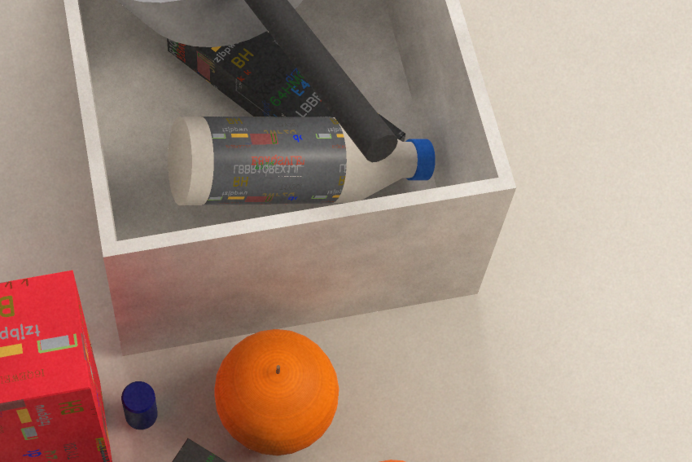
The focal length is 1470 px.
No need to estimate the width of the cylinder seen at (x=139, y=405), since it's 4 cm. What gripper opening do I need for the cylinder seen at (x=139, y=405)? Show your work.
Physical size ≈ 4.0 cm (from the question)
There's nothing to calculate: the width is 4.0 cm.
